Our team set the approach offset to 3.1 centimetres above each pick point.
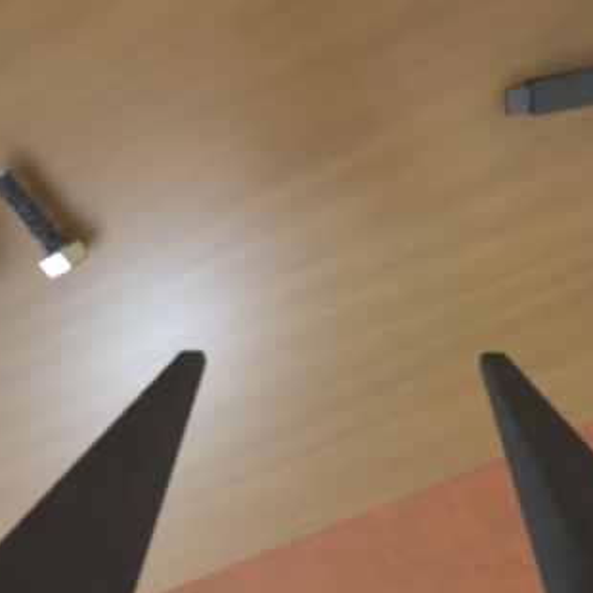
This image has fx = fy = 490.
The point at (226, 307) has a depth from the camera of 18.1 centimetres.
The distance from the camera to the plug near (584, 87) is 12.6 centimetres.
